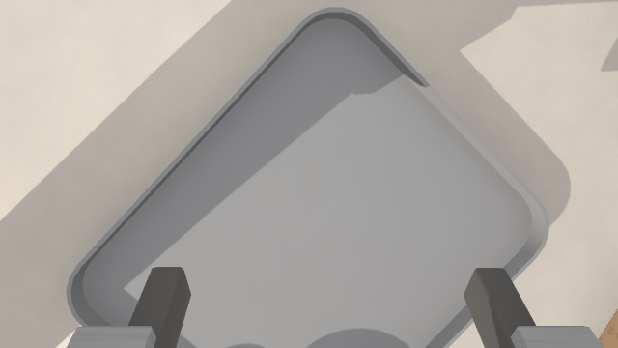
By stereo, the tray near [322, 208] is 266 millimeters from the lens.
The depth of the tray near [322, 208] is 266 millimeters.
